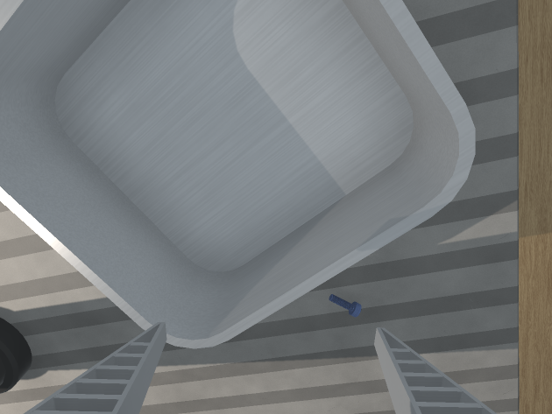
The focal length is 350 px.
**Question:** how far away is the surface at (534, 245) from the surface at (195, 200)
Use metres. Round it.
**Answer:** 1.31

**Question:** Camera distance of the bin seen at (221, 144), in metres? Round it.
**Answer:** 0.25

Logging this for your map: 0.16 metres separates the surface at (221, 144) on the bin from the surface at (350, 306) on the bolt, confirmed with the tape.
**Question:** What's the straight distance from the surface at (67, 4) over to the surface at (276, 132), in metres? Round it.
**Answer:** 0.13

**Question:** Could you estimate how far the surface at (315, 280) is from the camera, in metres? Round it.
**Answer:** 0.19

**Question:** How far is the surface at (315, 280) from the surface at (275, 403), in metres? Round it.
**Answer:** 0.21

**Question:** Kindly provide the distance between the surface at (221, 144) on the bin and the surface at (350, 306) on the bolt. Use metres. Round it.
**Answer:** 0.16

